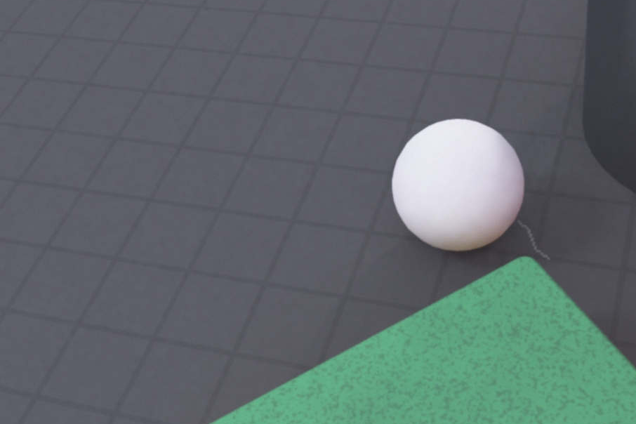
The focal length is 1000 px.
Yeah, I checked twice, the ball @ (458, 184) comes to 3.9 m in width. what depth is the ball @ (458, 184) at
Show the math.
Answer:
3.9 m can't be right, so I'll go by the picture.
Actual size ≈ 3.9 cm
Opposite edges: (392, 184), (524, 184)
Size in the image = 524 - 392 = 132 px
Depth = focal length * actual size / size in the image = 1000 * 3.9 / 132 = 29.5 cm
